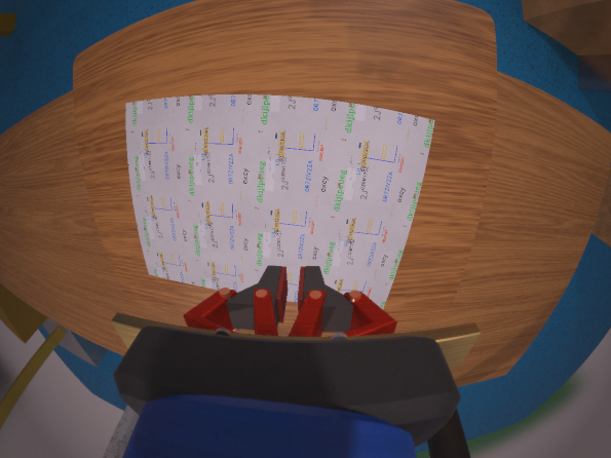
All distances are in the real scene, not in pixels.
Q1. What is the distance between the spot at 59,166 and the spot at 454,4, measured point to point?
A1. Looks like 0.5 meters.

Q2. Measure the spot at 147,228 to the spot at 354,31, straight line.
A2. Approximately 0.287 meters.

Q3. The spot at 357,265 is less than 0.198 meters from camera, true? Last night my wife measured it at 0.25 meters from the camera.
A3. no

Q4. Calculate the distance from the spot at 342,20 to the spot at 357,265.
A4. 0.231 meters

